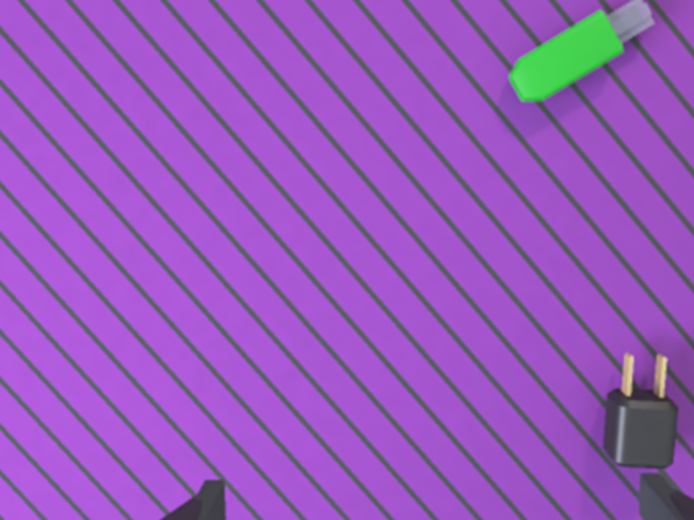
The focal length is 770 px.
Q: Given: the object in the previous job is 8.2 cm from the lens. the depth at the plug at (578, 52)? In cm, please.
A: Estimated at 28.1 cm.
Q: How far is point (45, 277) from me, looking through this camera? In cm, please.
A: Point (45, 277) sits about 31.7 cm away.
